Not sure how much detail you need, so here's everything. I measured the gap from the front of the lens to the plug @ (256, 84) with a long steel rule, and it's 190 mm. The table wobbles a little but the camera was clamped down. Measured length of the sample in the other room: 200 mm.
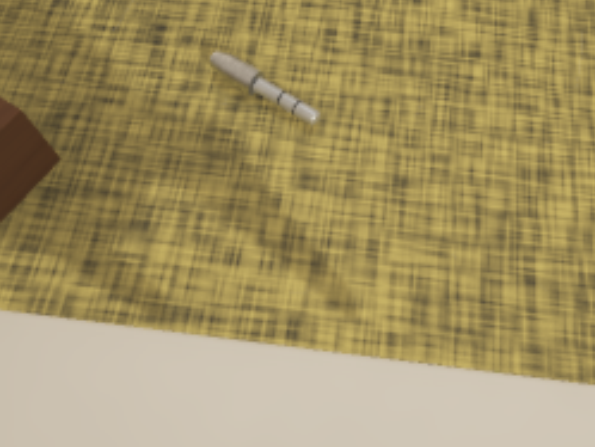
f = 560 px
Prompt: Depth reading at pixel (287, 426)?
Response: ~152 mm

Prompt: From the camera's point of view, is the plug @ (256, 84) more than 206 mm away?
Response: No

